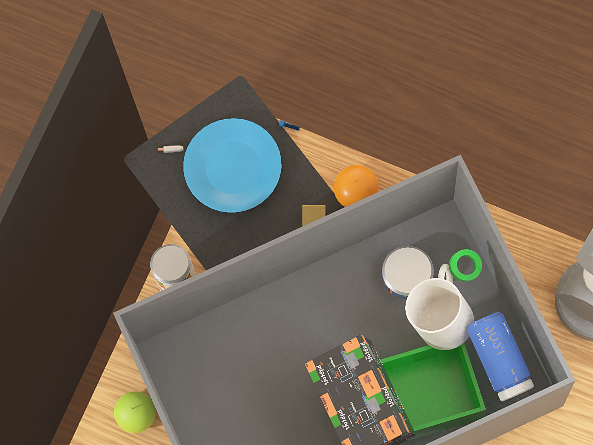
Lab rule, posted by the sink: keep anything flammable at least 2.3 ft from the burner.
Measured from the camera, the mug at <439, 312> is 10.9 ft away.
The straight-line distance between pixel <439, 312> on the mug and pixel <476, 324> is 0.3 ft.
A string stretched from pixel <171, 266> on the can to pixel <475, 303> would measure 1.7 ft.
